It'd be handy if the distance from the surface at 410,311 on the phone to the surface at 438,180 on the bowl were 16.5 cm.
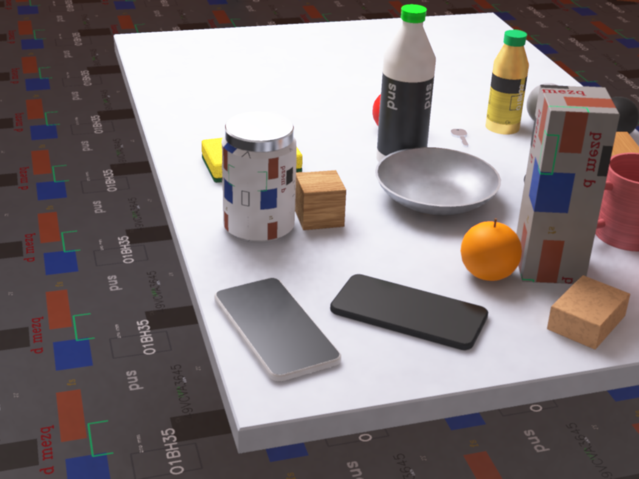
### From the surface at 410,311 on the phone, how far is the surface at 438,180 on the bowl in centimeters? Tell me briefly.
The distance is about 29.8 cm.

